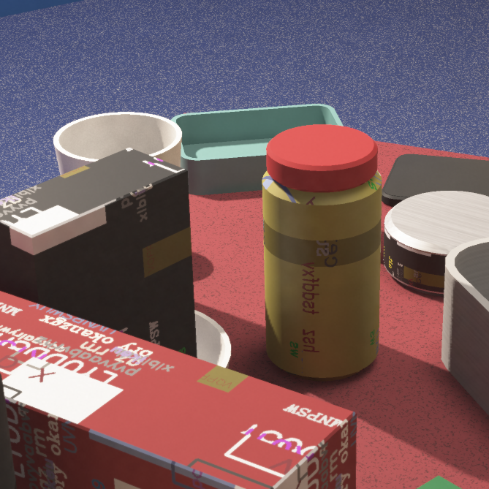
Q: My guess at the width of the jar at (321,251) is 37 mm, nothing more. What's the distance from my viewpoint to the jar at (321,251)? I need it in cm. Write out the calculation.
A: Real size ≈ 6.2 cm
Edge pixels: (264, 252), (380, 252)
Size in the image = 380 - 264 = 116 px
Focal length ≈ 1460 px
Depth = focal length · real size / size in the image = 1460 · 6.2 / 116 = 78.0 cm
